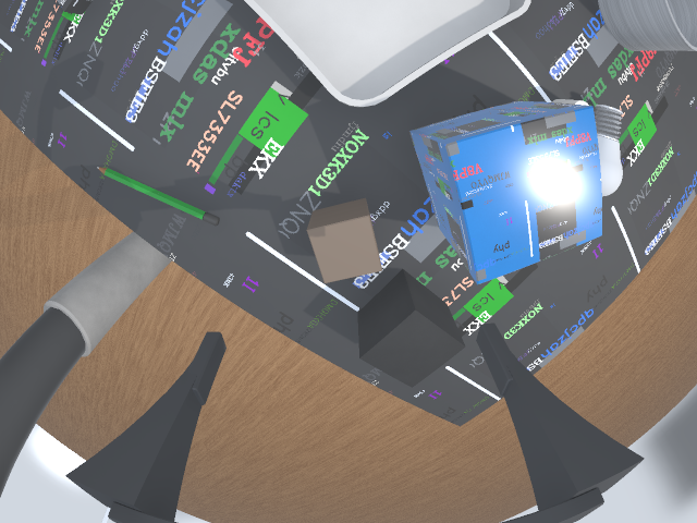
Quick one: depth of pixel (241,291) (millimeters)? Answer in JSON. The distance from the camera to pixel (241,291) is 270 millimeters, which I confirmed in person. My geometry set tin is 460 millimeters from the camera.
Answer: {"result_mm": 270}
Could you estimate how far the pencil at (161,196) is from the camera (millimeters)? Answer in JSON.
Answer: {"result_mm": 221}
